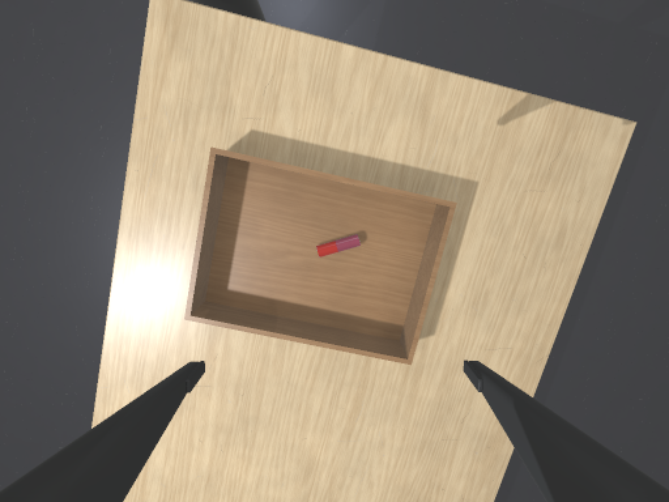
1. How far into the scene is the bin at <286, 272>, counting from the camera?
0.442 metres from the camera.
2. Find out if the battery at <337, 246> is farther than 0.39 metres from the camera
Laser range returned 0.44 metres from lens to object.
yes
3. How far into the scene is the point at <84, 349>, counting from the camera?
Depth: 1.321 metres.
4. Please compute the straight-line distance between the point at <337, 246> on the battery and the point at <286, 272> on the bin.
Straight line: 0.074 metres.
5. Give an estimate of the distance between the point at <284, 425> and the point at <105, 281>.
It comes to 1.066 metres.
